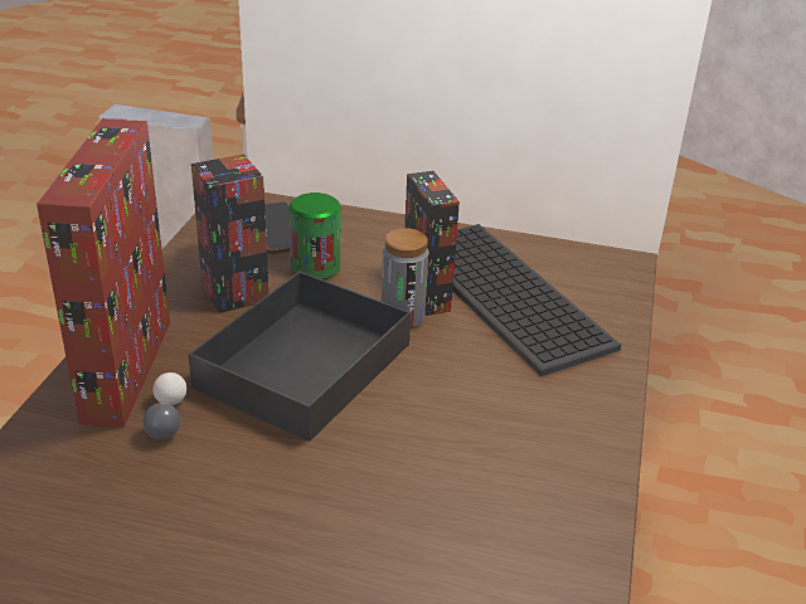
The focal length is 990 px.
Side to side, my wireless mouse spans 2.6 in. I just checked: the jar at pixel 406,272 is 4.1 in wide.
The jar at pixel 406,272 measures 4.1 in across.
